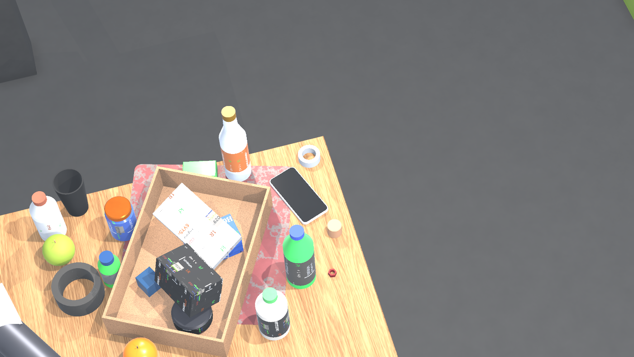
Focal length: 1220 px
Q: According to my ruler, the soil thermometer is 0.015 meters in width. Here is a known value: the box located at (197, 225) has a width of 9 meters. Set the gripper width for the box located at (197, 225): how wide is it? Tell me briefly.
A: Roughly 0.09 meters. The 9 meters figure must have the wrong number or unit.
